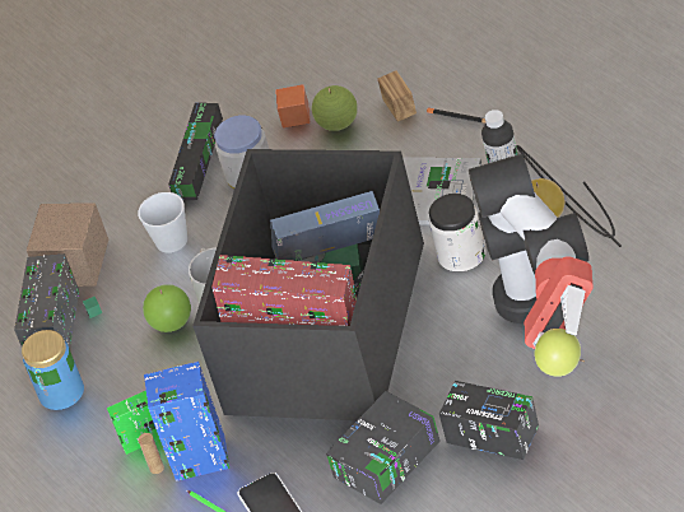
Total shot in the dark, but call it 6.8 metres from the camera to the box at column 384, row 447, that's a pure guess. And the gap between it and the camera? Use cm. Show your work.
True size ≈ 15.9 cm
Edges: (348, 484), (418, 409)
Apparent size = √((418 − 348)² + (484 − 409)²) = 103 px
Focal length ≈ 2790 px
Depth = focal length × true size / apparent size = 2790 × 15.9 / 103 = 430.7 cm
